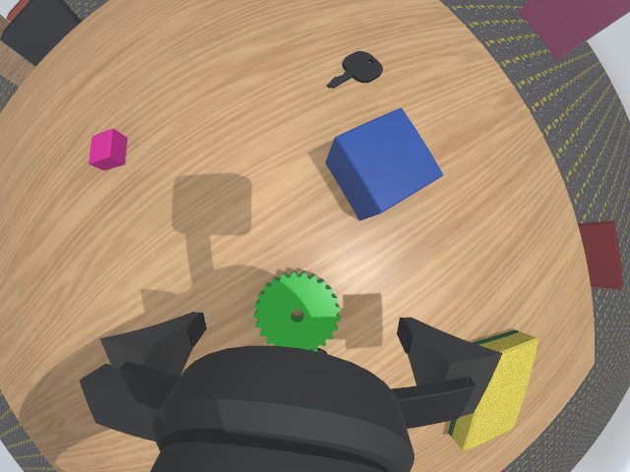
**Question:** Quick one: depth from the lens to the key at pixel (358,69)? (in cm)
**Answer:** 15.4

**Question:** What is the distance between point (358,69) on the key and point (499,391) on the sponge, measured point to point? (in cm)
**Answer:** 25.6

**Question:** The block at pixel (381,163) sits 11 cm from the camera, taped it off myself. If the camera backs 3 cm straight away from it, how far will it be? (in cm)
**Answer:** 14

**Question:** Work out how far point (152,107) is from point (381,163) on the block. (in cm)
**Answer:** 16

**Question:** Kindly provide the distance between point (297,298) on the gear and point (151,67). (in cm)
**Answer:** 20.4

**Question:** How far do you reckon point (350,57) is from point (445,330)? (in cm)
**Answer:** 20.1

